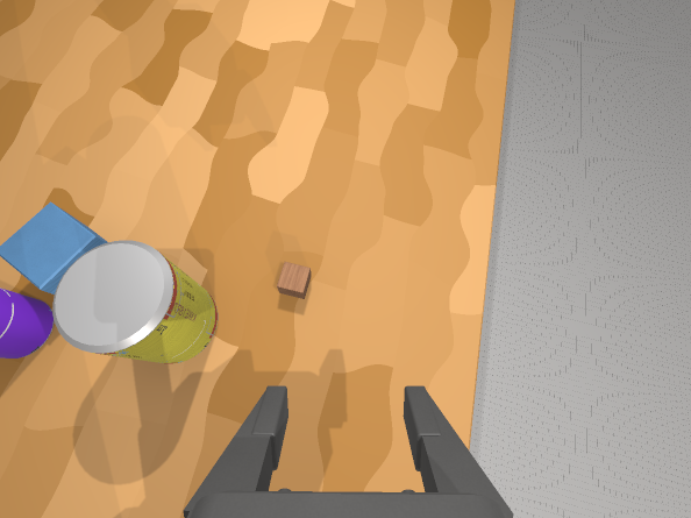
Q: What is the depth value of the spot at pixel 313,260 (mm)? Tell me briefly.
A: I'd say 349 mm.
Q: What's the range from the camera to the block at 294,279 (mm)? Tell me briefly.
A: Approximately 315 mm.
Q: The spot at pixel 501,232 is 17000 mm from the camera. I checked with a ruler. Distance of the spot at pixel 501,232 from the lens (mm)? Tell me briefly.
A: That 17000 mm doesn't fit this picture. I'd estimate 1147 mm.
